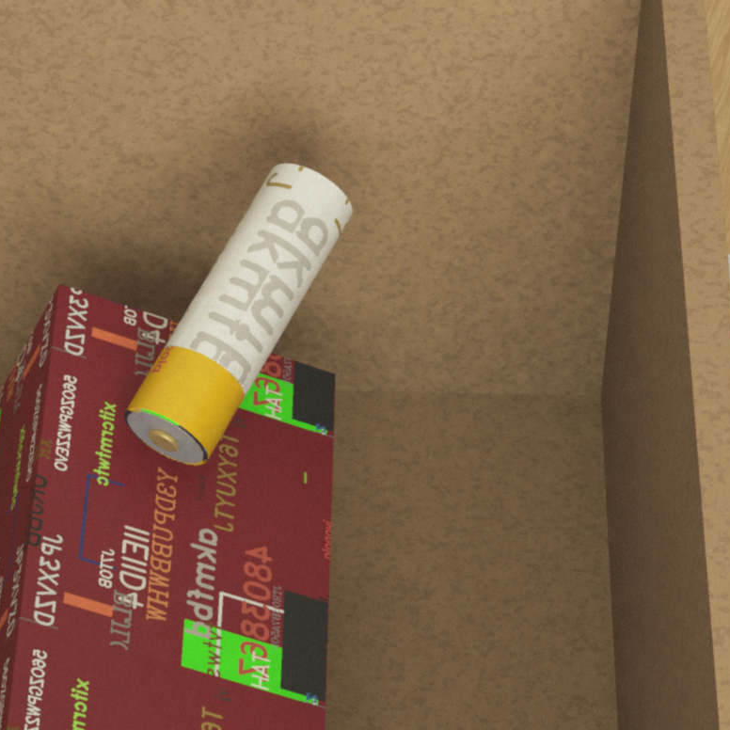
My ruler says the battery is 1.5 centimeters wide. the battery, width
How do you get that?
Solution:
True size ≈ 1.5 cm (as stated)
No estimate is needed, so the answer is 1.5 cm.
